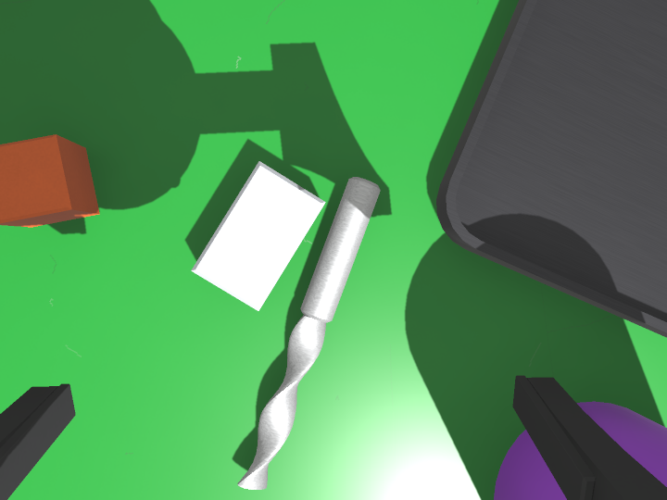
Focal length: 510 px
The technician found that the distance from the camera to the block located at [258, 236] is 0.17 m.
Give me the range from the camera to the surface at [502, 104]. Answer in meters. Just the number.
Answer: 0.19
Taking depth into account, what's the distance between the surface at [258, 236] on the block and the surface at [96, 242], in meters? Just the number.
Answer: 0.062
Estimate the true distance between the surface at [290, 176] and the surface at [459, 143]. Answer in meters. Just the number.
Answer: 0.064
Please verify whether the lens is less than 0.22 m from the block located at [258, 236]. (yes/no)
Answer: yes
